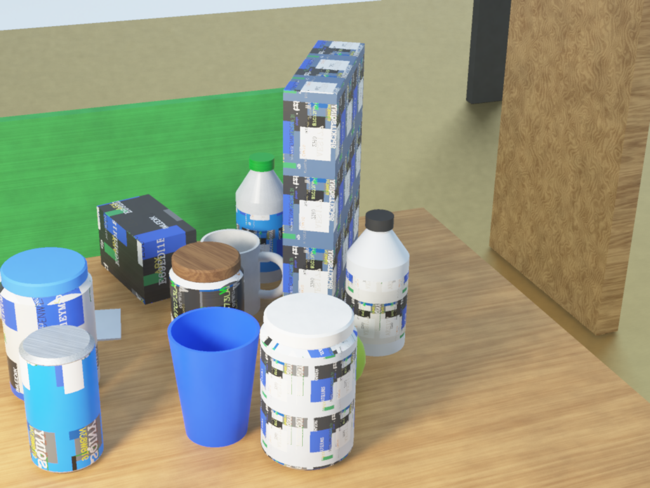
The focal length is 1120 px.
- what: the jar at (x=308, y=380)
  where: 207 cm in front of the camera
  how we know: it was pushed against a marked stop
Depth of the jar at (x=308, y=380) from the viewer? 207 cm
